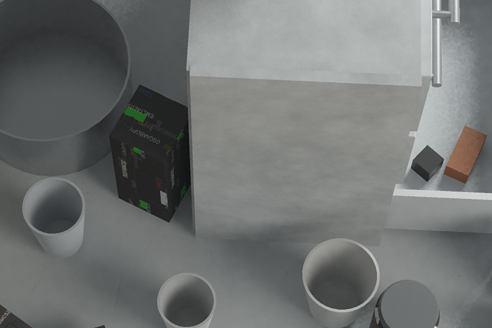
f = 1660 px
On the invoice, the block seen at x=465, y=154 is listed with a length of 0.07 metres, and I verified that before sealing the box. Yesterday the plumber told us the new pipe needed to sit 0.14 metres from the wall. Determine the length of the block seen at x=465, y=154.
0.07 metres
